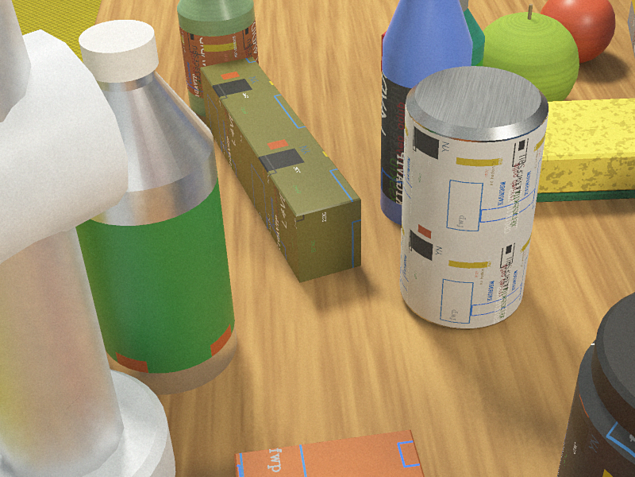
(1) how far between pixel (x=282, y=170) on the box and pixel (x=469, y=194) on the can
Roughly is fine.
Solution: 13 cm.
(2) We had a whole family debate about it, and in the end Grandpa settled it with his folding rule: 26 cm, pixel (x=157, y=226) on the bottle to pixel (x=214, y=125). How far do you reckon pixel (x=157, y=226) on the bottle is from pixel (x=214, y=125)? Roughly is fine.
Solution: 26 cm.
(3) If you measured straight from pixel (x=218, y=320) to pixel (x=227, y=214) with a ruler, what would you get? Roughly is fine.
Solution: 15 cm.
